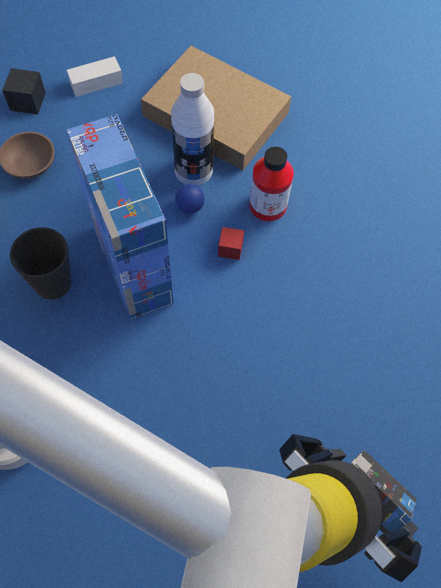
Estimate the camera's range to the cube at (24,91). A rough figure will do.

1 m

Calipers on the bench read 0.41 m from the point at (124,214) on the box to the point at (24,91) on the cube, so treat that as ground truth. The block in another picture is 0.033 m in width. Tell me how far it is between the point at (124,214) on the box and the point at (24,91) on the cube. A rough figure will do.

0.41 m

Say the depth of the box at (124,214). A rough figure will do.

0.71 m

